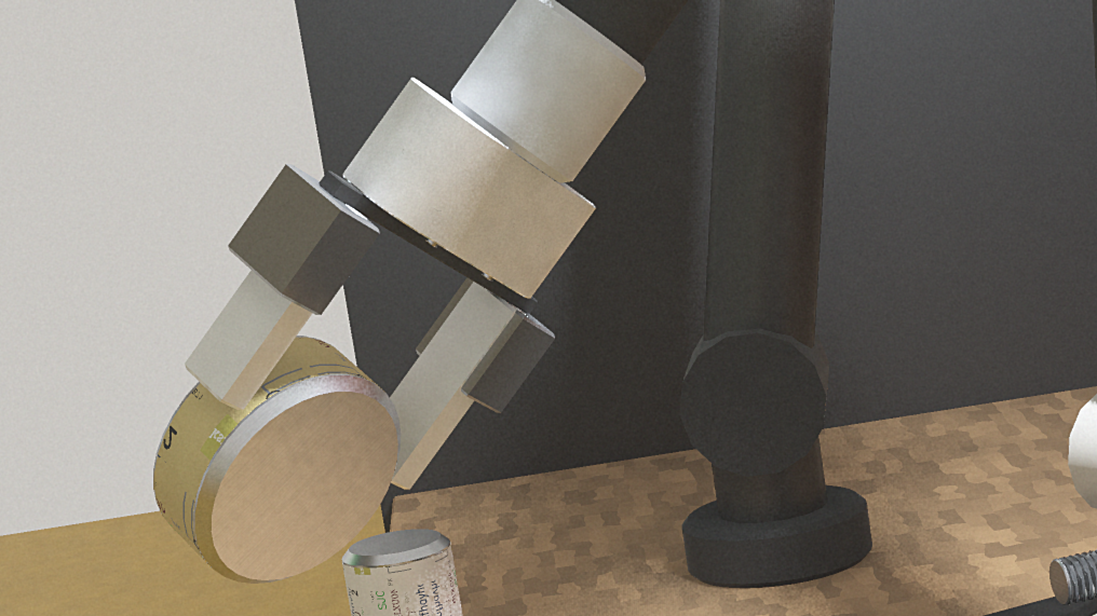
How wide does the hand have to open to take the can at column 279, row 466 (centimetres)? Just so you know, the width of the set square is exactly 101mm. 8.3
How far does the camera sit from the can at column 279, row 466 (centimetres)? 92.2
